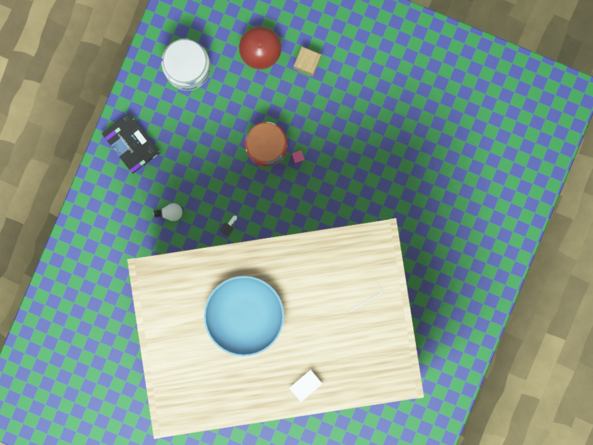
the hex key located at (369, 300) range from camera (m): 3.32
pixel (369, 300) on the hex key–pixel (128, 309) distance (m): 0.71
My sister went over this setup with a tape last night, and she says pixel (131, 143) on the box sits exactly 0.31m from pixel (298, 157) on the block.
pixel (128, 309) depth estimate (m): 3.86
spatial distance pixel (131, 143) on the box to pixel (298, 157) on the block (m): 0.31
